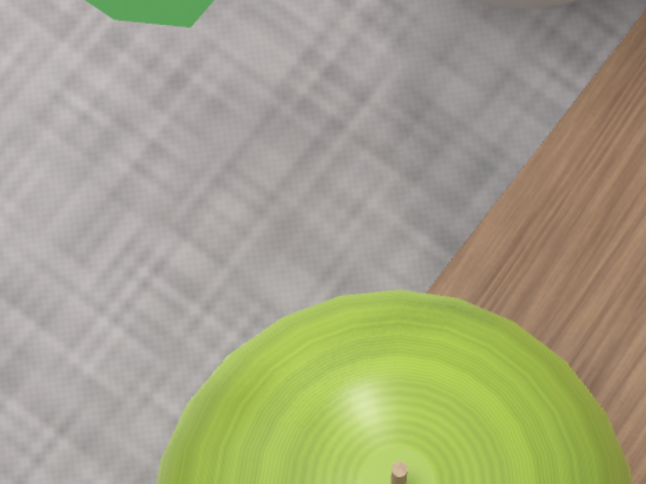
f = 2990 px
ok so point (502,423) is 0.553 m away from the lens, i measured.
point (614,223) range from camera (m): 0.653
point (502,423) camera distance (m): 0.553
